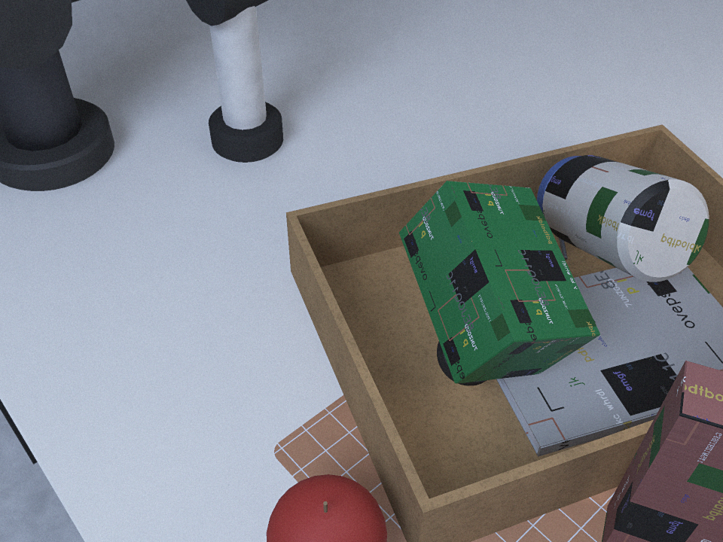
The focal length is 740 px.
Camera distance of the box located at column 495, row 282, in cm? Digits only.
52
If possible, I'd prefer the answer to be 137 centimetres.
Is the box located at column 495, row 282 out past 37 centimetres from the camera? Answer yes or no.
Yes
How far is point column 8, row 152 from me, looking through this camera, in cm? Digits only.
78
